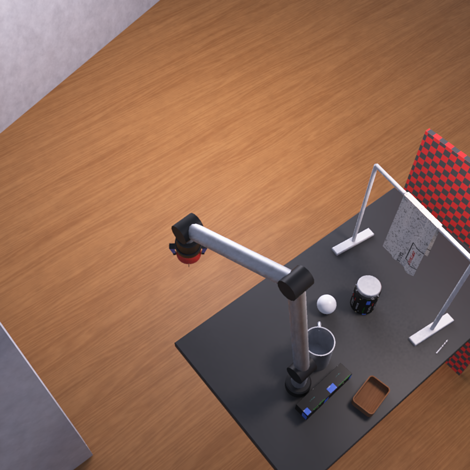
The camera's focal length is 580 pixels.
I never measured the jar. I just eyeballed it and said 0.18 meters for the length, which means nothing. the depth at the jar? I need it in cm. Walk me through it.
True span ≈ 13.0 cm
Edge pixels: (358, 313), (373, 276)
Span in pixels = sqrt((373 - 358)^2 + (313 - 276)^2) = 40 px
Distance from the camera = focal length * true span / span in pixels = 580 * 13.0 / 40 = 188.5 cm
